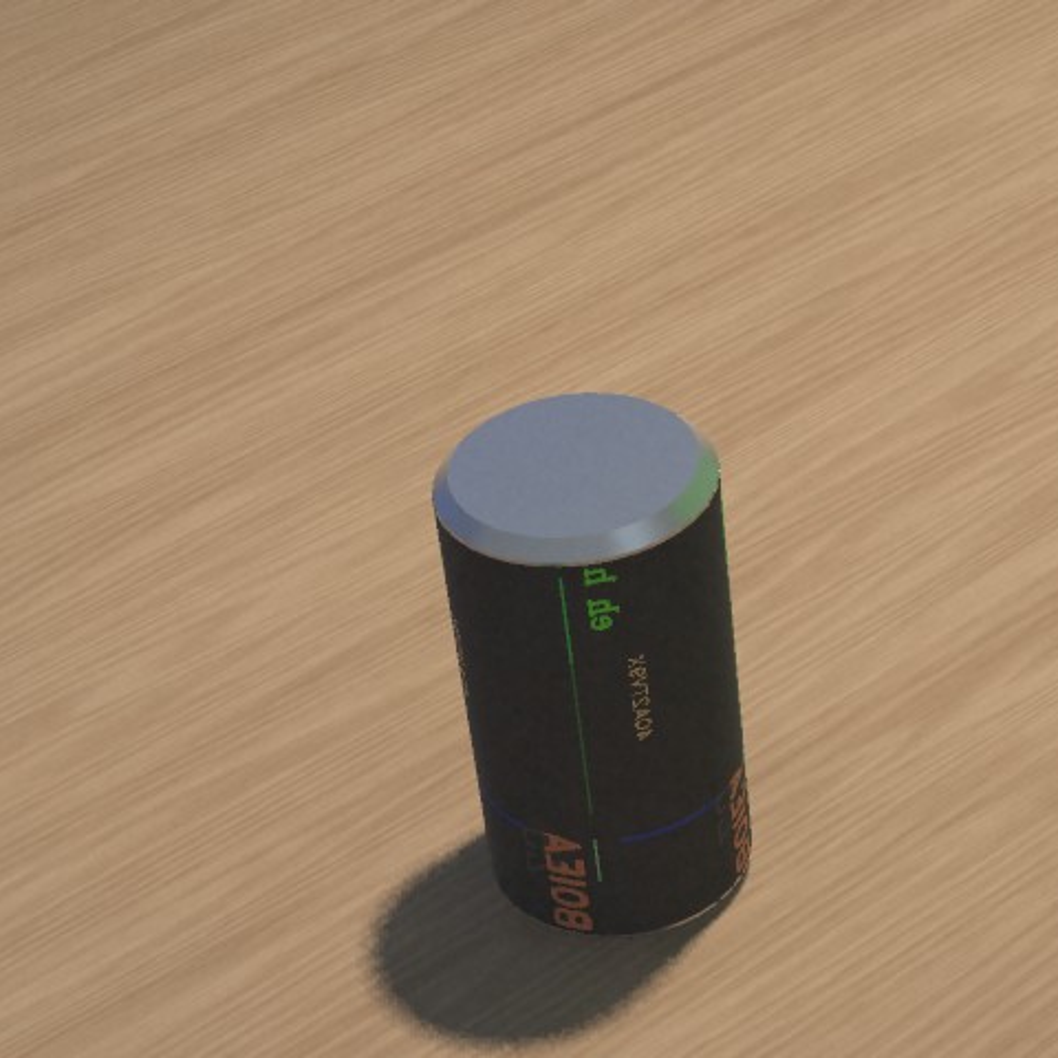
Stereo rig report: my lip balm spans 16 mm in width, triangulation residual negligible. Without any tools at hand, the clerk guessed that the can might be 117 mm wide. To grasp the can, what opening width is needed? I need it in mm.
63

